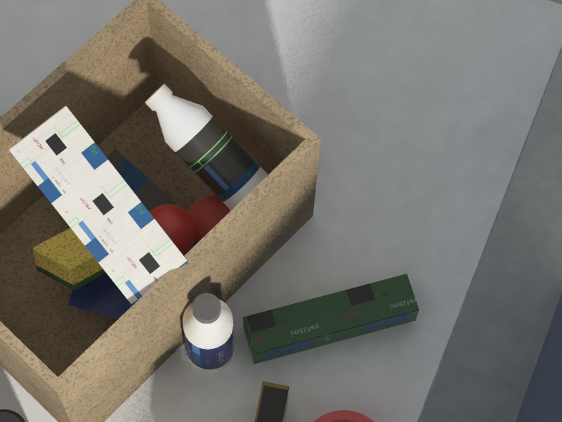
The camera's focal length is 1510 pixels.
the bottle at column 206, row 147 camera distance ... 1.63 m
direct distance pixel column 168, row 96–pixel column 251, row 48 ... 0.27 m
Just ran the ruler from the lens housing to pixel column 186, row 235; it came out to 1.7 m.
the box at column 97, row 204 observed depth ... 1.58 m
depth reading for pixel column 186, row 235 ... 1.7 m
